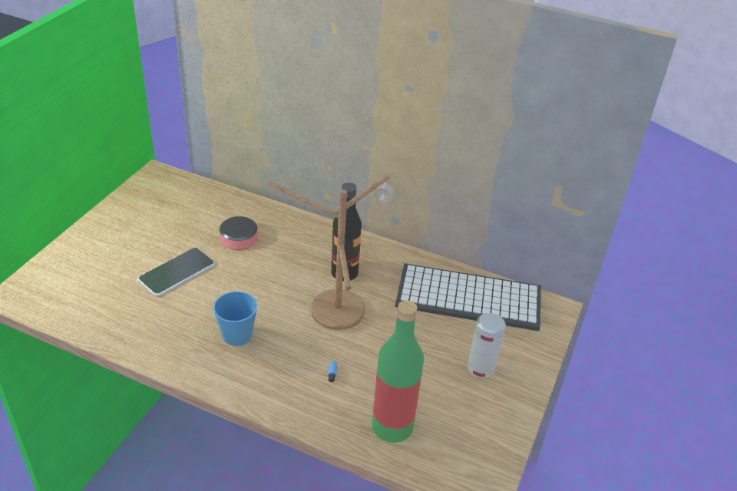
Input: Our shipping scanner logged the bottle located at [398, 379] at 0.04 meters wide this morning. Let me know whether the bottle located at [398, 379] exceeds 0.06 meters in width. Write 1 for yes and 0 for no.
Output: 0
